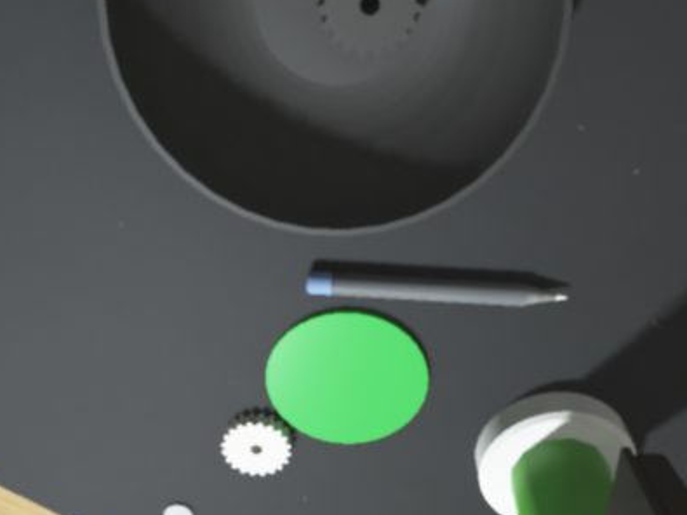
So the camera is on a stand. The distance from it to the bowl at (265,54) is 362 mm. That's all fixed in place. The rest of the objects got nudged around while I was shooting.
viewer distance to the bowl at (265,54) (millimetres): 362
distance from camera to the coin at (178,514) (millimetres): 515
